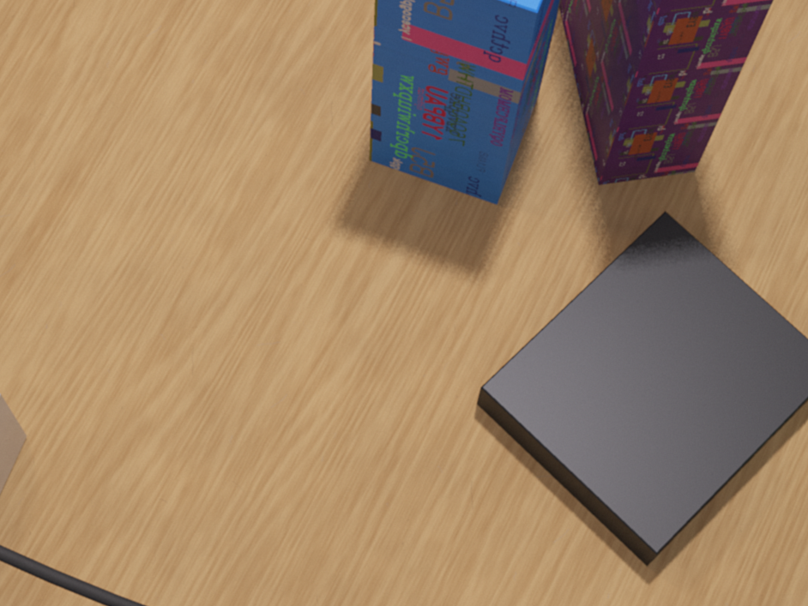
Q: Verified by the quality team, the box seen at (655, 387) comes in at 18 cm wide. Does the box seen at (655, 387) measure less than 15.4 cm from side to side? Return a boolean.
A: false
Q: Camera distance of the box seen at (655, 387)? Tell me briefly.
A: 108.7 cm from the camera.
